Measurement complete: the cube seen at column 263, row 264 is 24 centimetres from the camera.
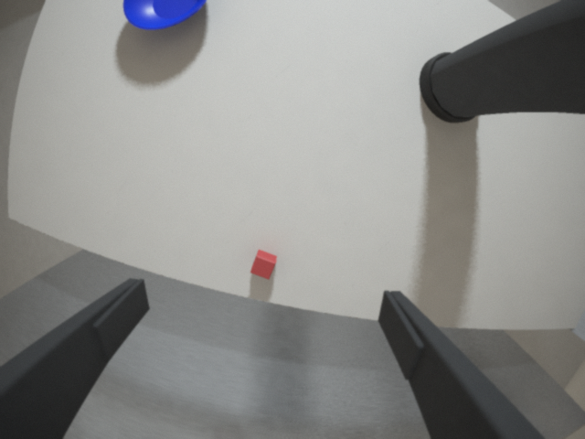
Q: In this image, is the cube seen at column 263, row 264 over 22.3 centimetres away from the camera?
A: Yes.
